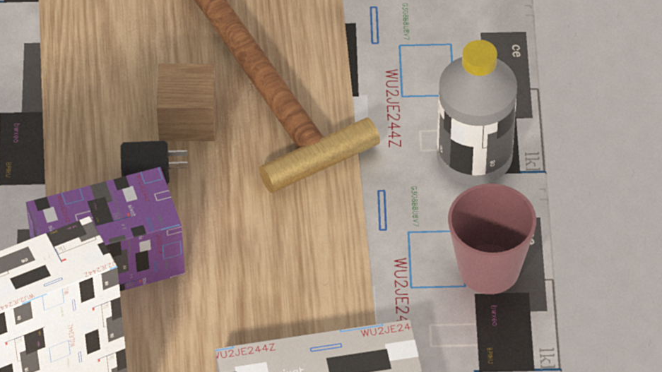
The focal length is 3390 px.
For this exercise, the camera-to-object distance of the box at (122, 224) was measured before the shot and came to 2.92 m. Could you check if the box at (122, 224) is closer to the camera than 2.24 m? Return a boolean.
False
